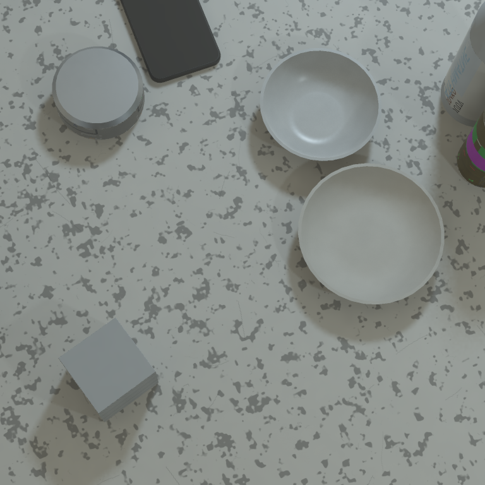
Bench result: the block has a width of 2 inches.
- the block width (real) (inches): 2
